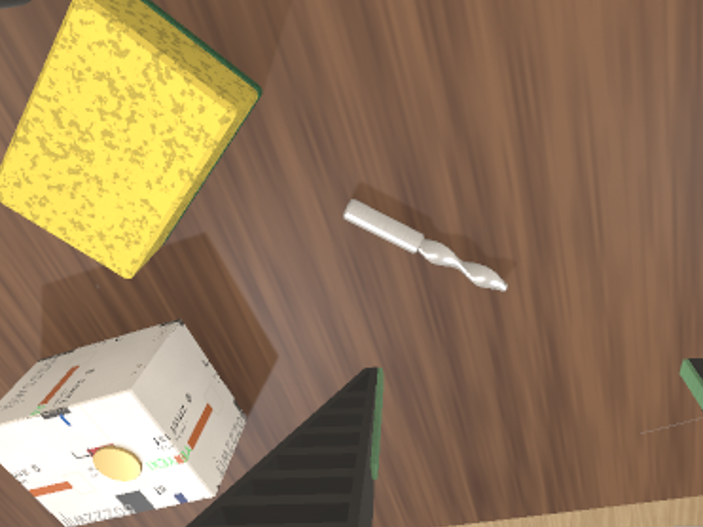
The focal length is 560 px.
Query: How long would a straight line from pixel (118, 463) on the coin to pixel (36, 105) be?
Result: approx. 16 cm
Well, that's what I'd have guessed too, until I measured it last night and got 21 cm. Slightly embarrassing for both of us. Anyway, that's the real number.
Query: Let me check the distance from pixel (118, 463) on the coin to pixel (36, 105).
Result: 21 cm
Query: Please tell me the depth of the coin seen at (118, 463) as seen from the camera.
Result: approx. 35.6 cm
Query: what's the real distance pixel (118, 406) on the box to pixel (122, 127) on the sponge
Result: approx. 15.9 cm
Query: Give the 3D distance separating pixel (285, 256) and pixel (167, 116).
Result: approx. 11.4 cm
